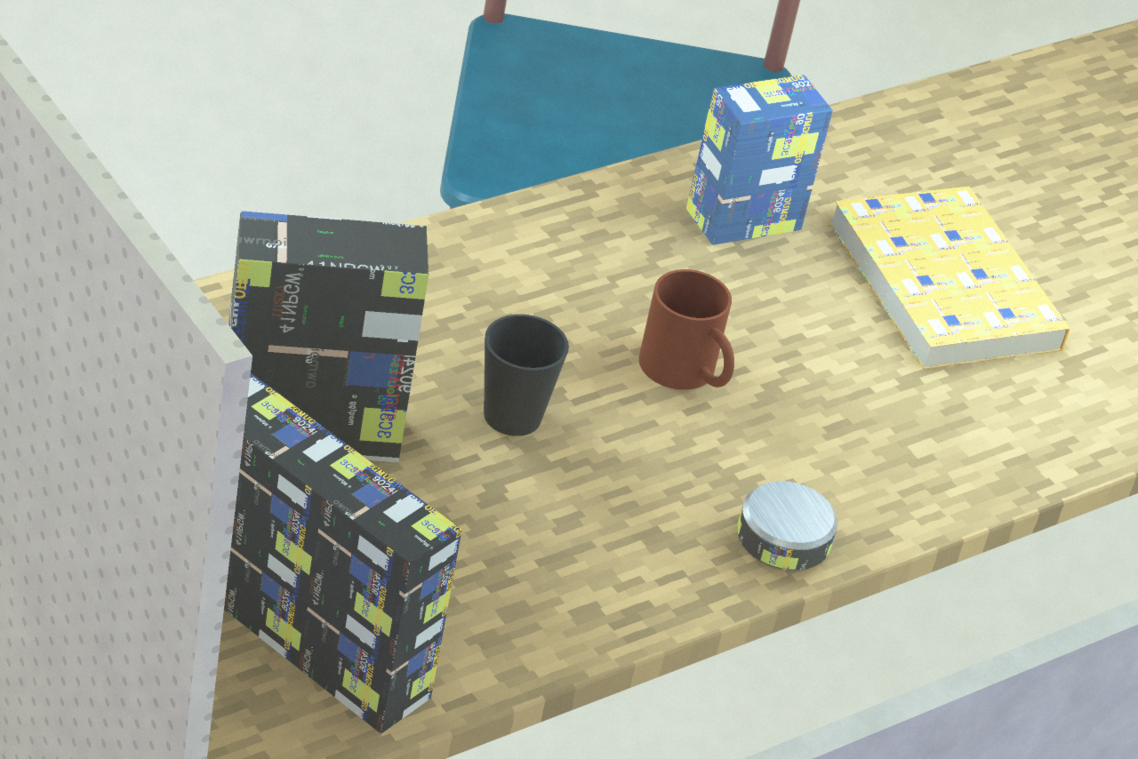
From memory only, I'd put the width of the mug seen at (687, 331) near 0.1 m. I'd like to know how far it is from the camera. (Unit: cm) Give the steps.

Actual span ~ 7.6 cm
Edge pixels: (645, 329), (725, 329)
Span in pixels = 725 - 645 = 80 px
Focal length ~ 2970 px
Depth = focal length * actual span / span in pixels = 2970 * 7.6 / 80 = 282.1 cm
